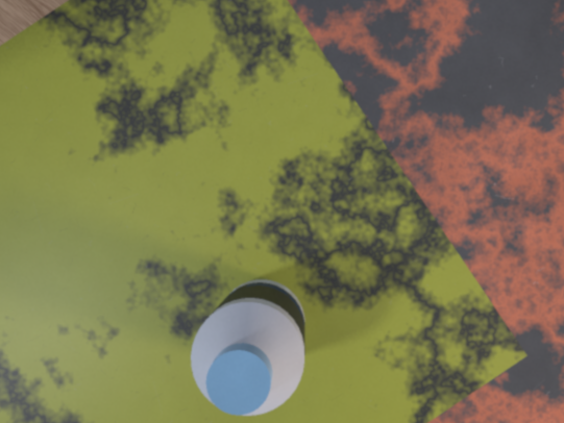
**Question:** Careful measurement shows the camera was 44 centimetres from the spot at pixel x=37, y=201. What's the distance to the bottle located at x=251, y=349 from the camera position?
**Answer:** About 29.2 centimetres

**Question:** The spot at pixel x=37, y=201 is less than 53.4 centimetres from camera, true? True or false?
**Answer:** True

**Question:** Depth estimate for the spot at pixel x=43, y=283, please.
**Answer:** About 44 centimetres

